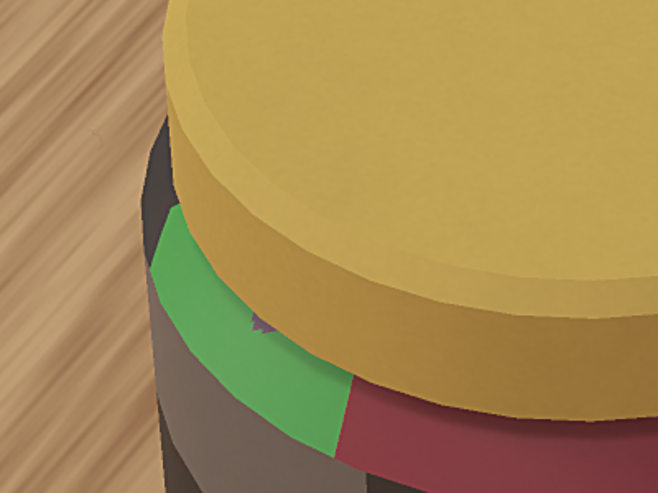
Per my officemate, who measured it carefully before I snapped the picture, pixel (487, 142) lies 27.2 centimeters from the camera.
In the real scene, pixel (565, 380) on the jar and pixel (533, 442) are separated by 0.8 centimeters, point to point.
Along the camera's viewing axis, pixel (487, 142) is 27.2 centimeters out.
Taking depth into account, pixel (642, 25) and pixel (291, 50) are 2.8 centimeters apart.
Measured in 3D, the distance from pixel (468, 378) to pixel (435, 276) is 0.9 centimeters.
